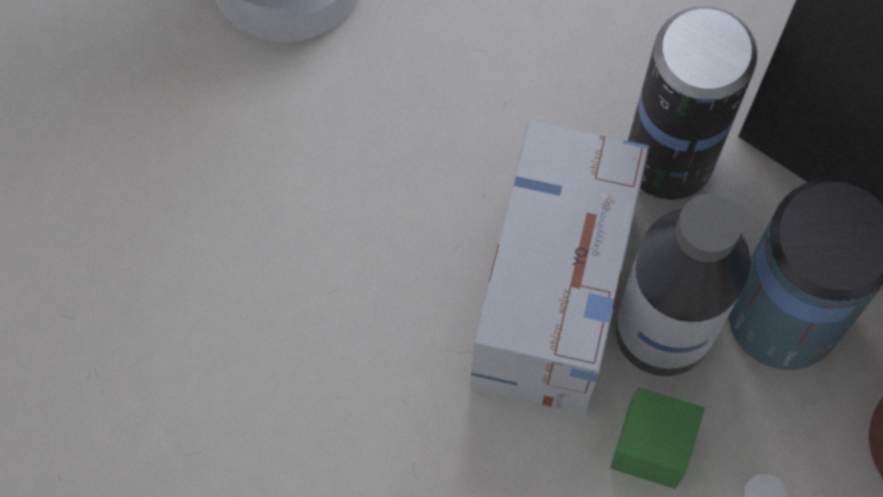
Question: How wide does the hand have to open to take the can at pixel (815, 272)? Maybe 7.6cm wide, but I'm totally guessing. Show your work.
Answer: Distance from the camera ≈ 79.2 cm
Edge pixels: (762, 235), (861, 312)
Size in pixels = √((861 − 762)² + (312 − 235)²) = 125 px
Focal length ≈ 1560 px
Physical size = distance from the camera × size in pixels / focal length = 79.2 × 125 / 1560 = 6.3 cm
